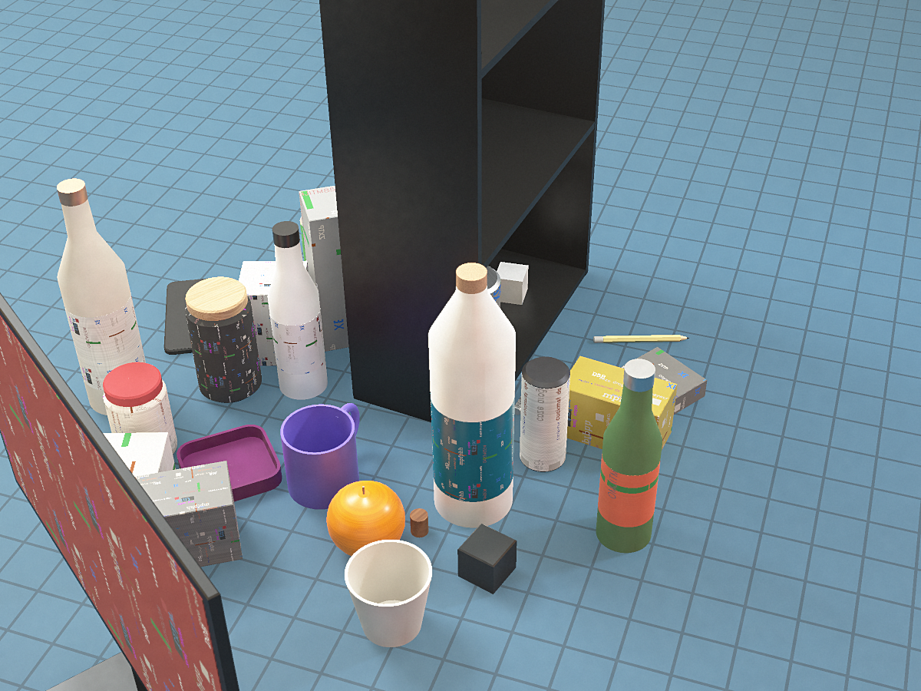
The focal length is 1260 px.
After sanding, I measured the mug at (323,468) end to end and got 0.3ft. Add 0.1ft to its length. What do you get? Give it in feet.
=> Going by the figure you gave, it's 0.4ft.
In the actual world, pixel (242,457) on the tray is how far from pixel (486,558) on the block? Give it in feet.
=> Straight line: 0.9ft.
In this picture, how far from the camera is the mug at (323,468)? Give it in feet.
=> The camera is 3.5ft from the mug at (323,468).
